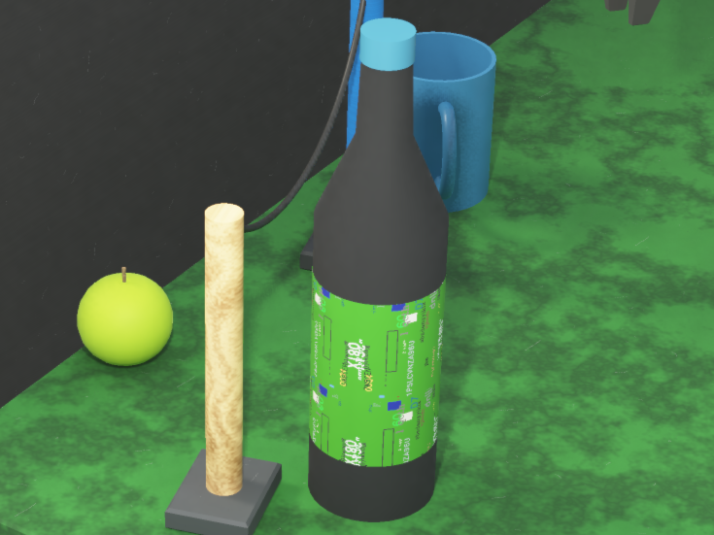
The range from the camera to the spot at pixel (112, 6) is 2.09 m.
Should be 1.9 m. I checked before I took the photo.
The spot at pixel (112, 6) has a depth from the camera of 1.9 m.
